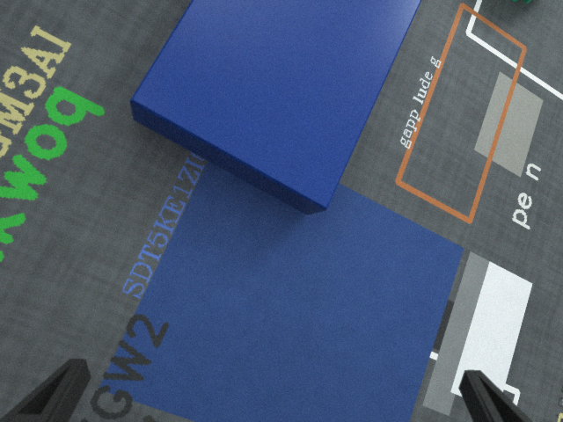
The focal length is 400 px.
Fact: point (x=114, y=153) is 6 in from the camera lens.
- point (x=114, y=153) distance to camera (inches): 6
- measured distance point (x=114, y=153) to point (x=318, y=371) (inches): 5
